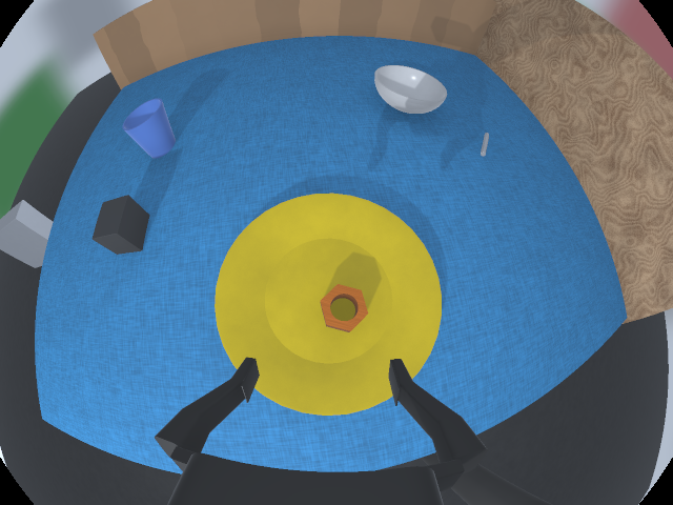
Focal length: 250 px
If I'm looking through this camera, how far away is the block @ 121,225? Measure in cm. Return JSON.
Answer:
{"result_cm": 20.5}
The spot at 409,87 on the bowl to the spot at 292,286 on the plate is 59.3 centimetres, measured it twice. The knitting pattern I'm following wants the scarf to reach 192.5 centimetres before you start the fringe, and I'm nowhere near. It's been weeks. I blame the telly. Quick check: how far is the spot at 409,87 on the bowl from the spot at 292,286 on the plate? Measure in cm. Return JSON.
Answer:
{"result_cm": 59.3}
